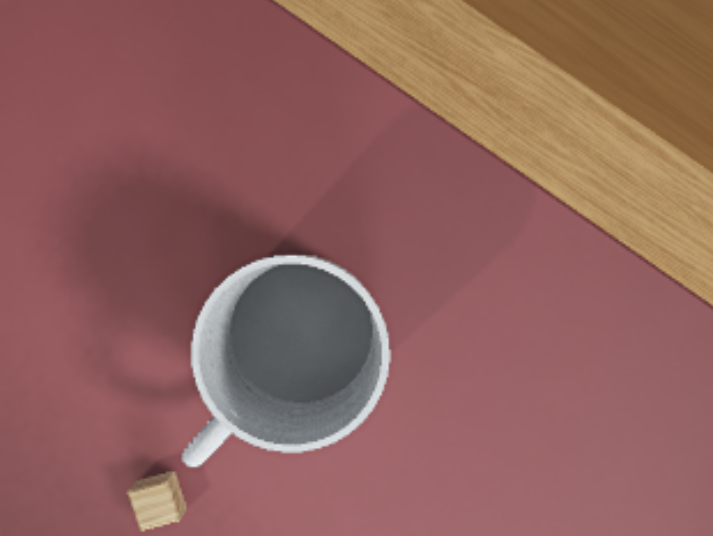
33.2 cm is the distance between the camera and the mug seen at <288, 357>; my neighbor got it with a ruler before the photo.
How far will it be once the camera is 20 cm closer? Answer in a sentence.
That would be 13.2 cm.
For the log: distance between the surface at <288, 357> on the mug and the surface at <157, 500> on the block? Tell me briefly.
7.8 cm
